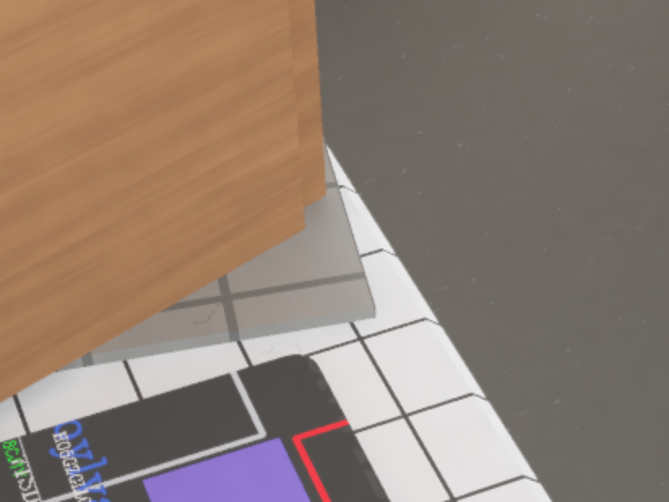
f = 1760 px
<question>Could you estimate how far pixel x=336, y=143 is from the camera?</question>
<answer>about 68.9 inches</answer>
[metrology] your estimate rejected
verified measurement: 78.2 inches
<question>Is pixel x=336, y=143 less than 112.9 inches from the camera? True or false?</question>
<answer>true</answer>
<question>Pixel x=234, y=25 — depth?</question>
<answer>about 9.4 inches</answer>
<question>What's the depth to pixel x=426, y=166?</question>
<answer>about 76.8 inches</answer>
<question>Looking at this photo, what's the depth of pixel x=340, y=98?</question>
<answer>about 80.6 inches</answer>
